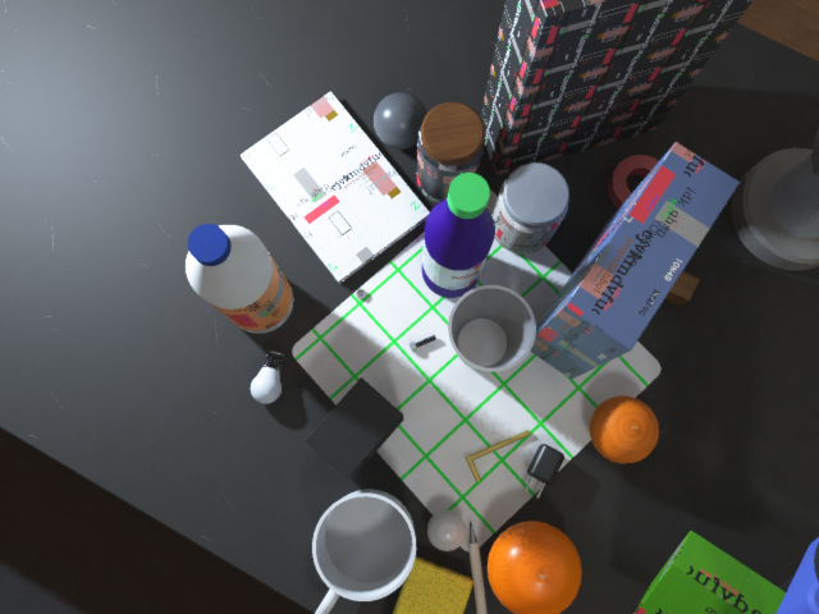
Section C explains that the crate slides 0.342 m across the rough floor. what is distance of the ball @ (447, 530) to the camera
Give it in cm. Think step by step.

Actual span ≈ 3.4 cm
Opposite edges: (428, 530), (465, 530)
Span in pixels = 465 - 428 = 37 px
Focal length ≈ 760 px
Depth = focal length · actual span / span in pixels = 760 · 3.4 / 37 = 69.8 cm
